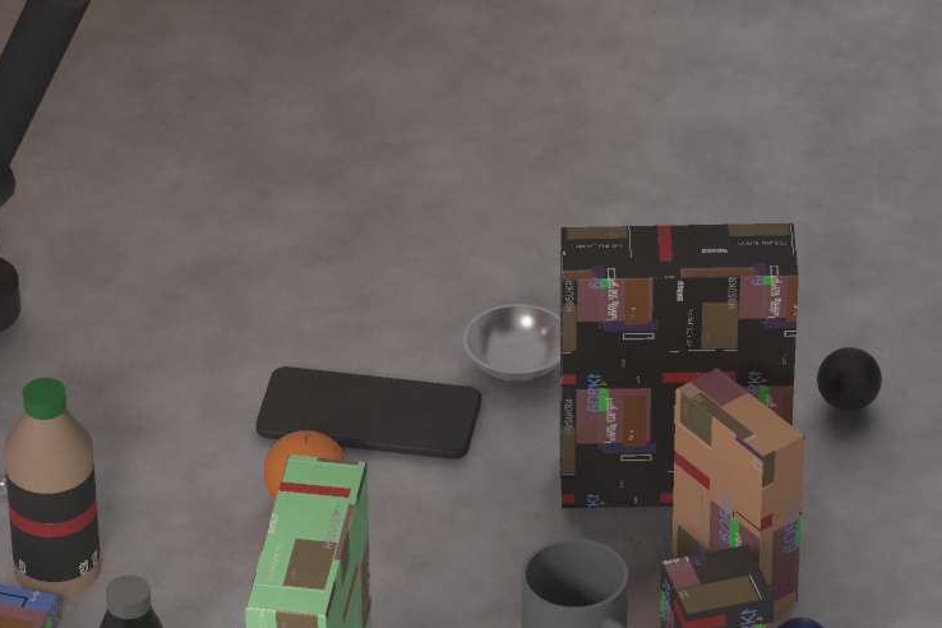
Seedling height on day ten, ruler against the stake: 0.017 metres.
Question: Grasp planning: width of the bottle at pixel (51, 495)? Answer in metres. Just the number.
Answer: 0.06

